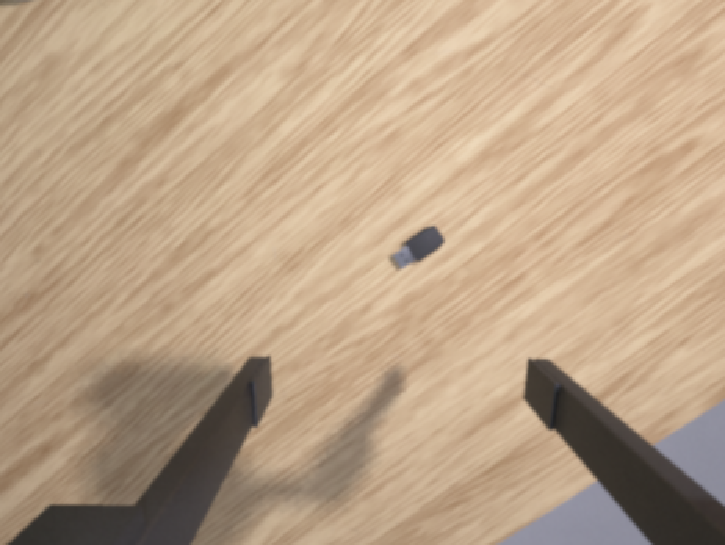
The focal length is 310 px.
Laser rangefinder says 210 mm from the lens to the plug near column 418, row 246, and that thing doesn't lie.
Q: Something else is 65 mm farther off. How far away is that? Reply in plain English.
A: That would be 275 mm.
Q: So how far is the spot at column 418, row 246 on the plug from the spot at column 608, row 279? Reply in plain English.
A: I get 140 mm.
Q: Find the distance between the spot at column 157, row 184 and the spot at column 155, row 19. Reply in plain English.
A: Straight line: 98 mm.
